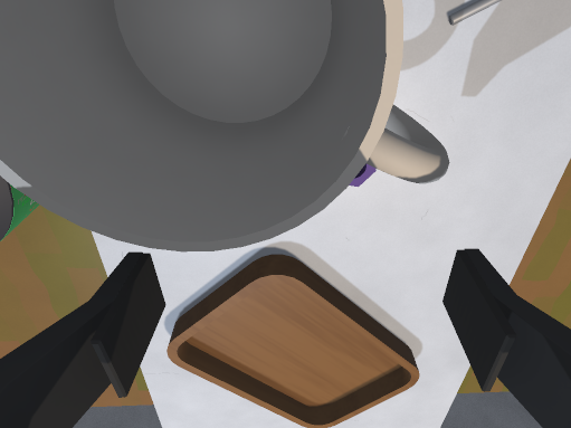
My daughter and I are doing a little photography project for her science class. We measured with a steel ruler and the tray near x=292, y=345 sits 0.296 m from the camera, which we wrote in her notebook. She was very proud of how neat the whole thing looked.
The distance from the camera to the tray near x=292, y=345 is 0.296 m.
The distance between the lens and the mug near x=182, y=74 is 0.169 m.
